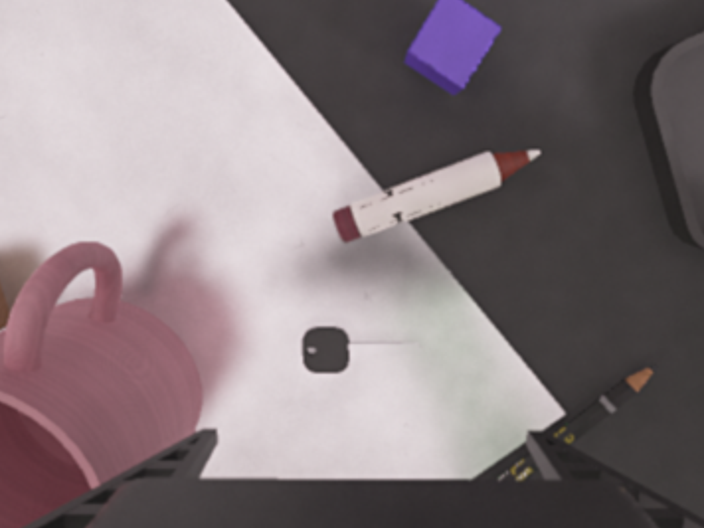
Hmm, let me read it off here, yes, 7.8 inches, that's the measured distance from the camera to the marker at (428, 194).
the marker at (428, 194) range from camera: 7.8 inches
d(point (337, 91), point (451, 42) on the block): 2.1 inches
